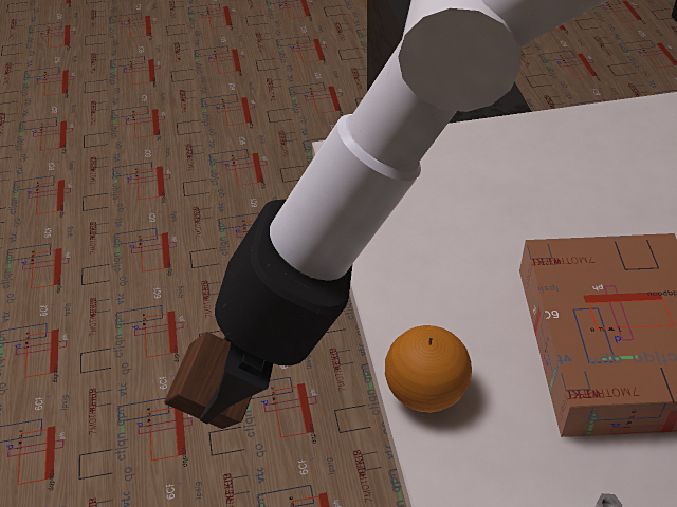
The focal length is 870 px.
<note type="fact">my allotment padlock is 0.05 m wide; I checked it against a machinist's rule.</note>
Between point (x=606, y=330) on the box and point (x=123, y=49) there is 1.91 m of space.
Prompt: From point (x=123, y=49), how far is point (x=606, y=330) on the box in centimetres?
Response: 191 centimetres

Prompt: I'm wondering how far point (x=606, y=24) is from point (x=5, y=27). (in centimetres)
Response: 166.1 centimetres

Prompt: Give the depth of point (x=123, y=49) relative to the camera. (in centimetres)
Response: 234.1 centimetres

